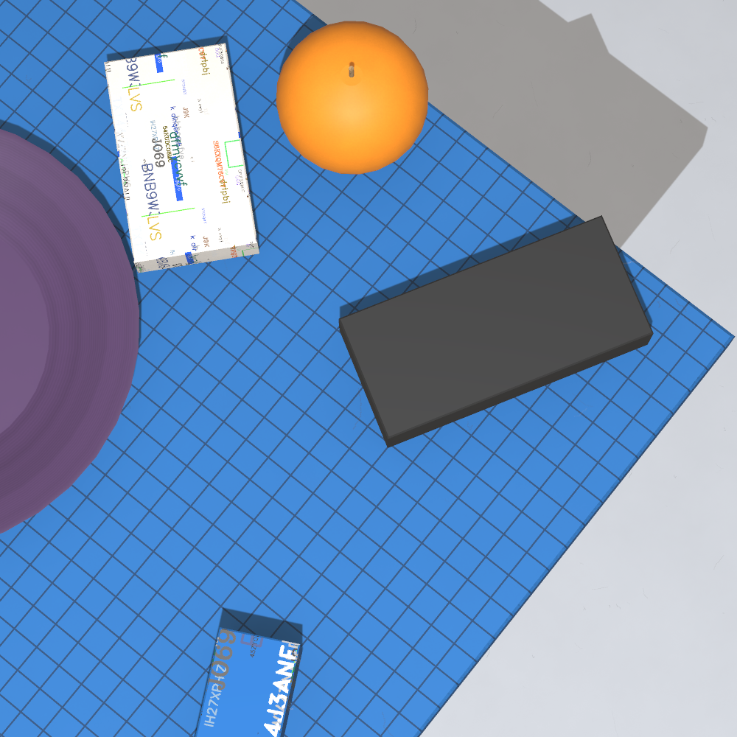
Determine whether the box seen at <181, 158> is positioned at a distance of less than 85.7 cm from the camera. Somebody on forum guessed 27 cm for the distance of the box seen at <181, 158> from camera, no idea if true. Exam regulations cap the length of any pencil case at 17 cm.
no

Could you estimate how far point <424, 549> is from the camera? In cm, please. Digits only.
115.7

